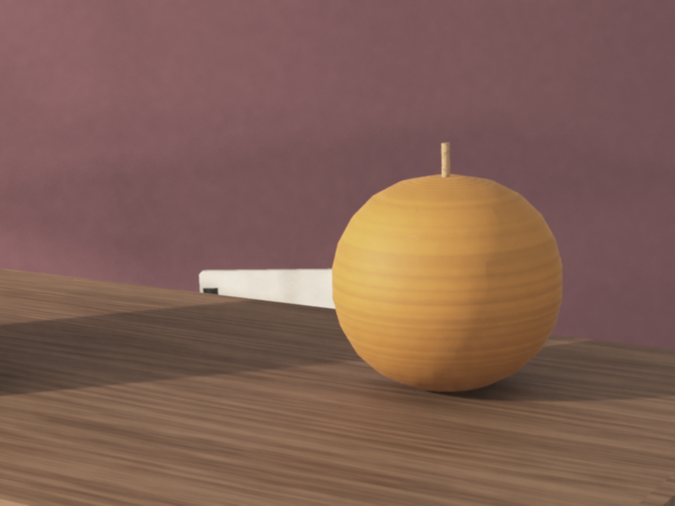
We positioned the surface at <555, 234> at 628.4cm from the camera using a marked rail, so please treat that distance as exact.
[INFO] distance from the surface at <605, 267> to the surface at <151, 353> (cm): 596.7
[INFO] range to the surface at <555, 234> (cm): 628.4
